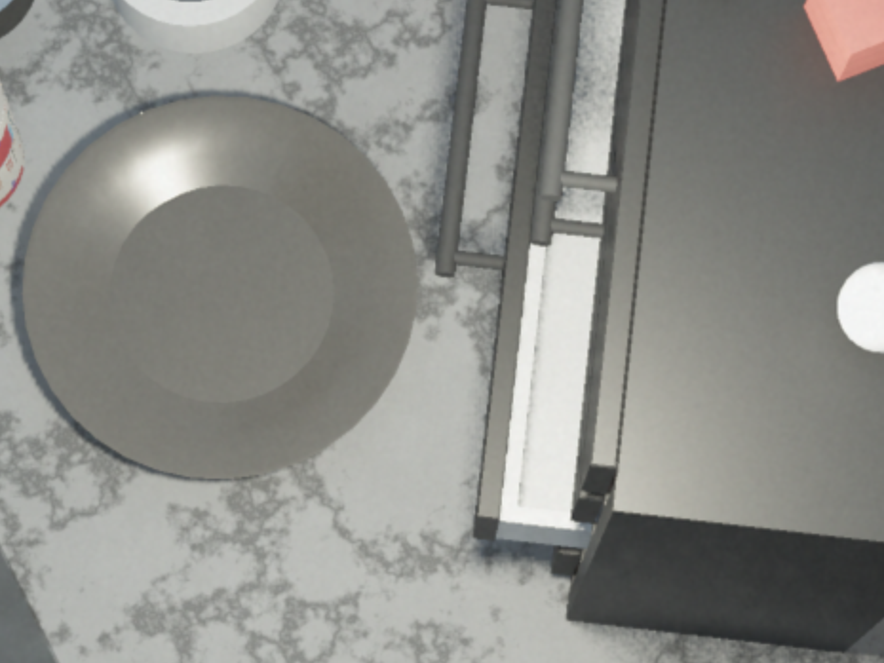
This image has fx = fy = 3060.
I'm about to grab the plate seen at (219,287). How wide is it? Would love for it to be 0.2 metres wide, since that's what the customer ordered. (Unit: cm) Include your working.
Distance ~ 171.1 cm
Edge pixels: (23, 287), (417, 287)
Size in pixels = 417 - 23 = 394 px
Real size = distance * size in pixels / focal length = 171.1 * 394 / 3060 = 22.0 cm
